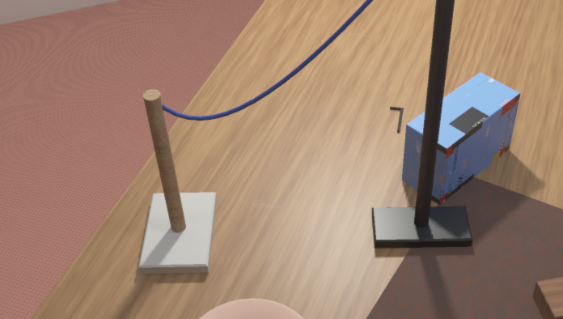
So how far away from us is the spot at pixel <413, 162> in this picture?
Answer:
97 cm
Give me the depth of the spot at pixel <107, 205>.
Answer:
218.9 cm
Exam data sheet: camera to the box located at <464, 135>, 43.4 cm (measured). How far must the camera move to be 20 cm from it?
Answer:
23.4 cm
